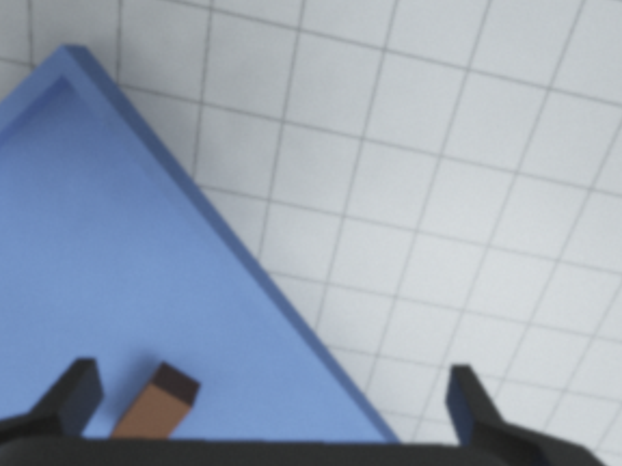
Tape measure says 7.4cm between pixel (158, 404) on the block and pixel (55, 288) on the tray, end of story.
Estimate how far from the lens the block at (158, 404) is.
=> Approx. 23.1cm
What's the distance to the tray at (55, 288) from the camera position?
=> Approx. 23.5cm
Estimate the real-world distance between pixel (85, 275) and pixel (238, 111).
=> Approx. 10.5cm
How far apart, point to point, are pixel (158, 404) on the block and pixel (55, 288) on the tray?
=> 7.4cm
